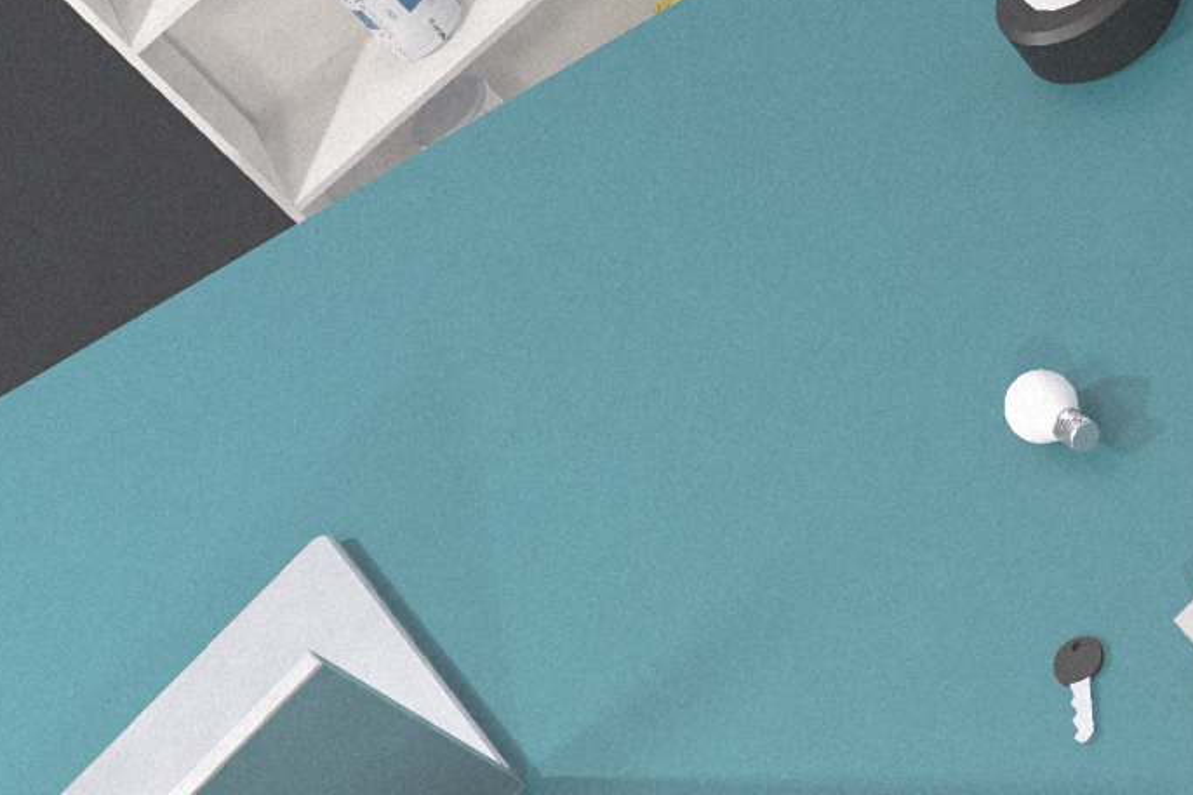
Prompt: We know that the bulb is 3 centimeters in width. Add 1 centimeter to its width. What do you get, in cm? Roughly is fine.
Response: 4 centimeters

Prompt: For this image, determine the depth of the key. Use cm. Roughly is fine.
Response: Around 98 centimeters

